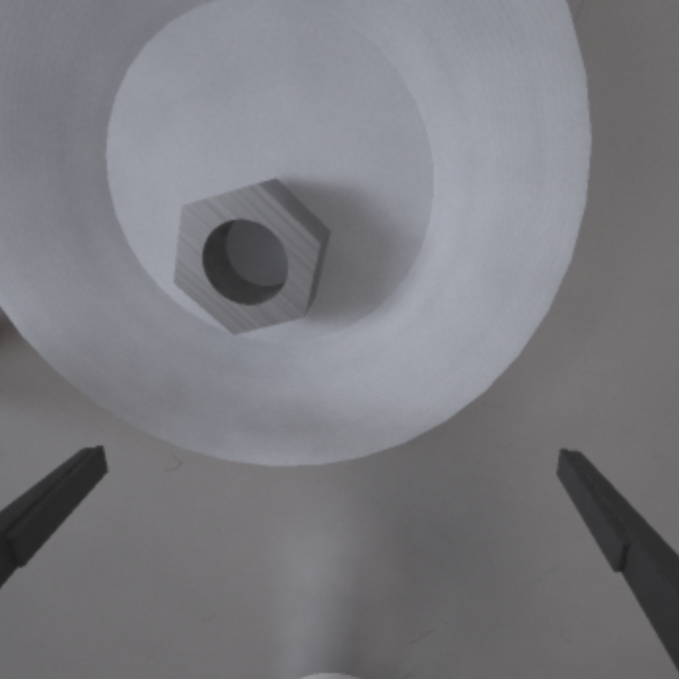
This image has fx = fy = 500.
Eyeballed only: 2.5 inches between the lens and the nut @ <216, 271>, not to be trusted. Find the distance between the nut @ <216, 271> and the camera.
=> Roughly 4.9 inches.
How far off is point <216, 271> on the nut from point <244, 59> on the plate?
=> Roughly 1.9 inches.
